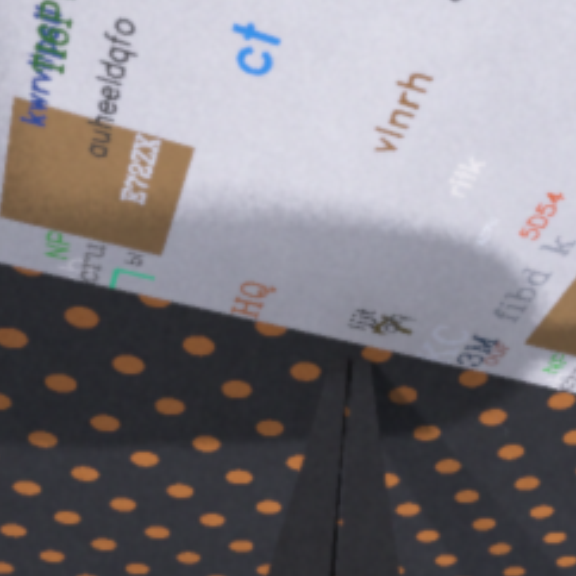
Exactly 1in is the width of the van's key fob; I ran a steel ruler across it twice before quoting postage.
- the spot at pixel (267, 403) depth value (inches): 6.2
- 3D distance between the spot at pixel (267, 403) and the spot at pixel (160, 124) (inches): 2.7
